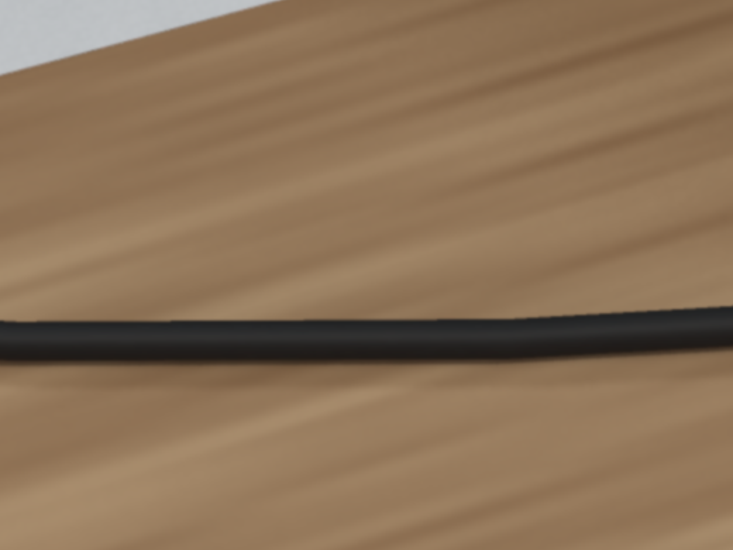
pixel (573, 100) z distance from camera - 0.31 m
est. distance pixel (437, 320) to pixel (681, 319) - 0.022 m
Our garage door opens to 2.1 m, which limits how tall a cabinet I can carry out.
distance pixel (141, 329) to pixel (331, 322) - 0.017 m
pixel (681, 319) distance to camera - 0.289 m
